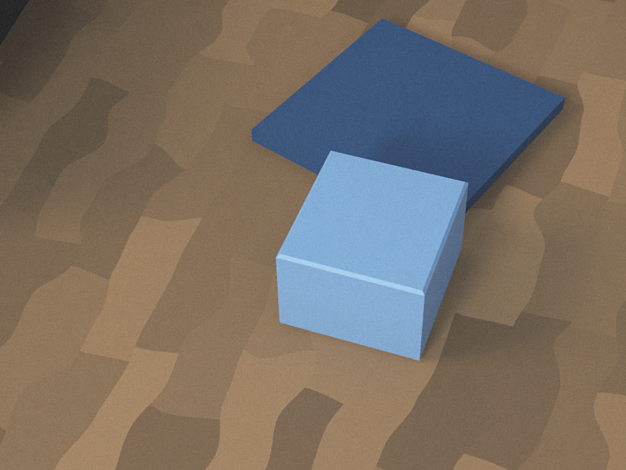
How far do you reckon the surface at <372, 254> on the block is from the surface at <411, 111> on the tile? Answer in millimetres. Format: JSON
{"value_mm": 109}

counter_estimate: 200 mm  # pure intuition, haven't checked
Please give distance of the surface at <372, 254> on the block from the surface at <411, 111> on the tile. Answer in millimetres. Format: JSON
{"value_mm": 109}

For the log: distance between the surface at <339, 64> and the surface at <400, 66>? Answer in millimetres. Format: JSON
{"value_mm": 25}

